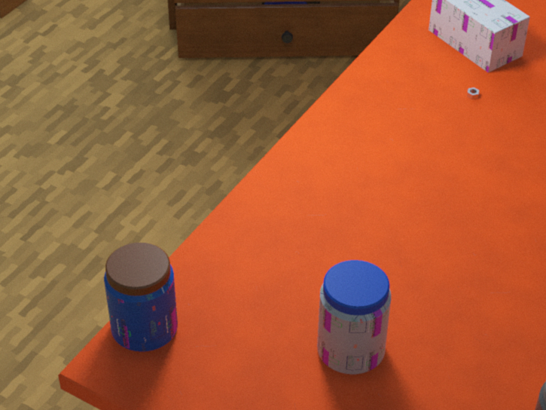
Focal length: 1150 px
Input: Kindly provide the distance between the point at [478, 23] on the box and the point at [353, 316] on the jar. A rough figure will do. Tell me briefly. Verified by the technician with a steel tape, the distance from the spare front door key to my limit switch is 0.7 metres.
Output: Straight line: 0.6 metres.
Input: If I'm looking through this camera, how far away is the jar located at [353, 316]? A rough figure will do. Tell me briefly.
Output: Looks like 1.3 metres.
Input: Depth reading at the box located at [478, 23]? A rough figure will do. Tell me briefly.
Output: The depth is 1.7 metres.
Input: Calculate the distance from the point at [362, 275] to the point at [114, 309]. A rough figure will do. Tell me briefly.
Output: About 0.3 metres.
